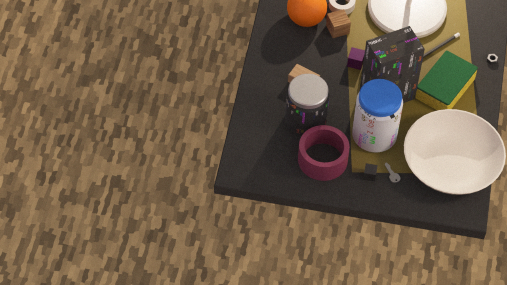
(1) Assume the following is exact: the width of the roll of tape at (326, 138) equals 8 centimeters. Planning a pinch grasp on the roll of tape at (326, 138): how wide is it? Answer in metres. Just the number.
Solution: 0.08
